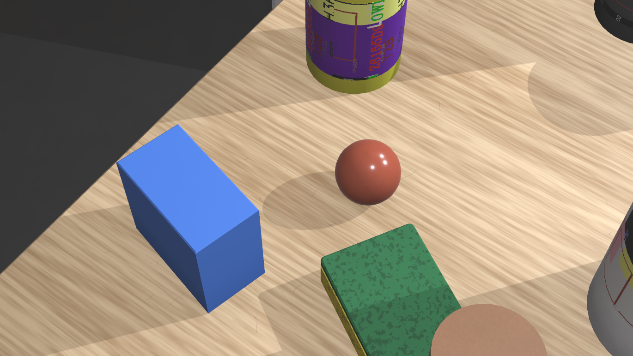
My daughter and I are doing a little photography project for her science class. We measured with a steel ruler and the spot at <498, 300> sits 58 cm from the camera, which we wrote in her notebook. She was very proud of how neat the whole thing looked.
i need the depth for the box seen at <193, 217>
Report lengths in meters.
0.524 metres
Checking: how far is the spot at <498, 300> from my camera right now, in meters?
0.58 metres
